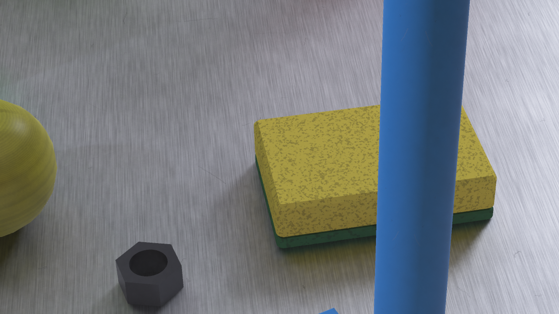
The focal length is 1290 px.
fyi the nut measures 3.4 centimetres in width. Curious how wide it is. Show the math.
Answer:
True size = 3.4 cm, as given
Answer: 3.4 cm
